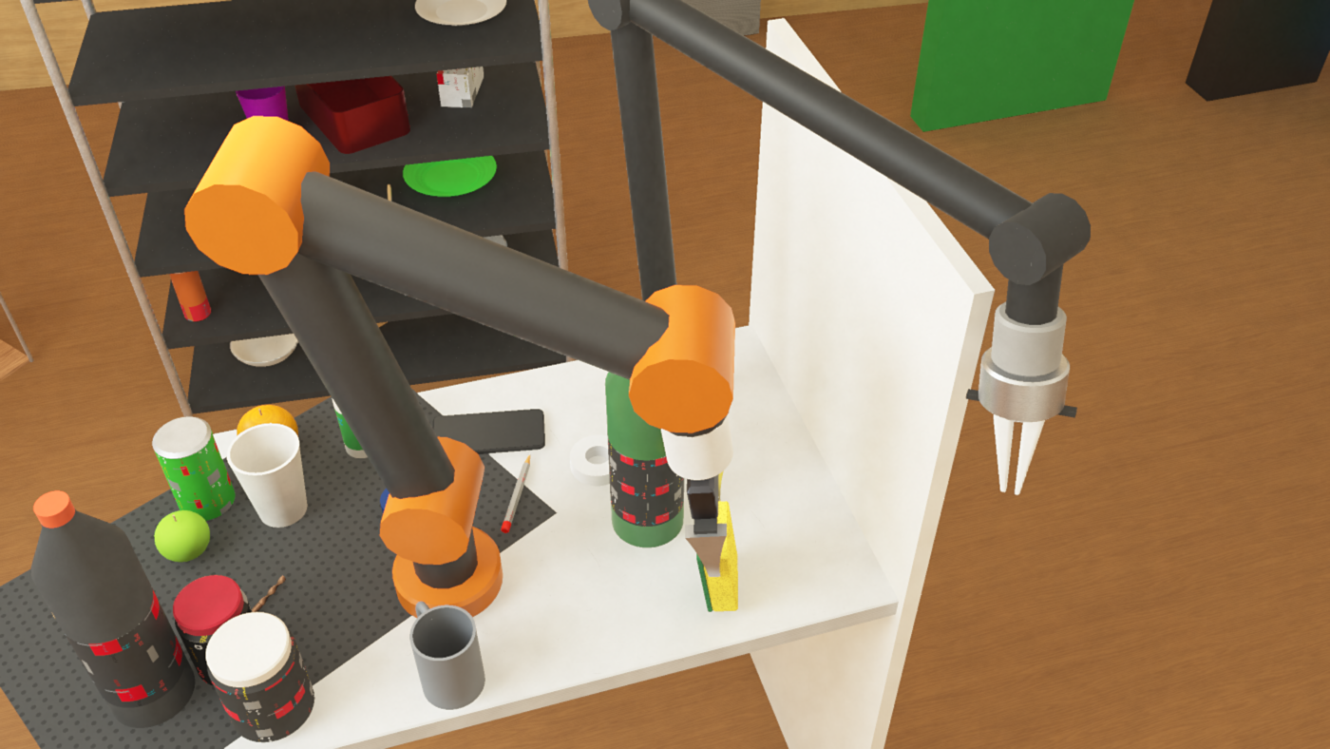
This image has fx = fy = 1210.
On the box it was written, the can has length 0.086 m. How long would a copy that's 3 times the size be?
0.258 m
